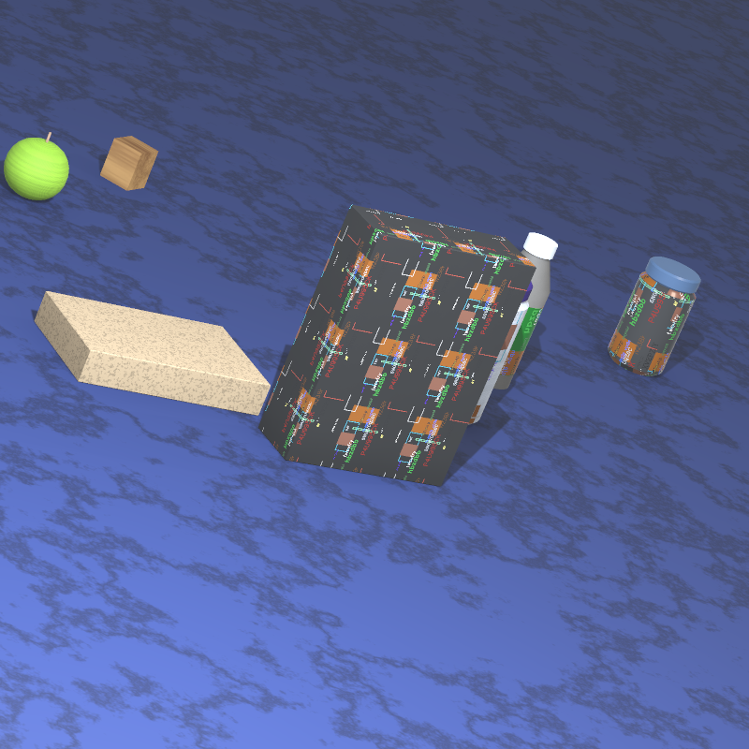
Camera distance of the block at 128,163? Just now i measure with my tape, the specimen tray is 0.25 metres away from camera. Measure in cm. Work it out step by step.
Physical span: about 4.5 cm
Edge pixels: (107, 154), (150, 171)
Span in the image = sqrt((150 - 107)^2 + (171 - 154)^2) = 46 px
Focal length: about 3750 px
Depth = focal length * physical span / span in the image = 3750 * 4.5 / 46 = 366.8 cm
